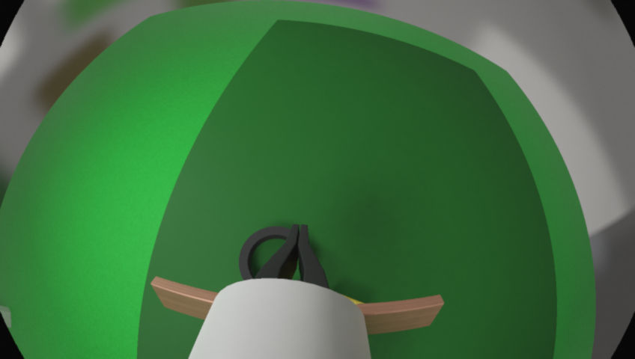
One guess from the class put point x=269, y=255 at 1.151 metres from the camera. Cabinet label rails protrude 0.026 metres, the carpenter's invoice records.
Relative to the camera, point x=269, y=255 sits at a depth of 0.288 metres.
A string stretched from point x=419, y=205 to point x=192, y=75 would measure 2.133 metres.
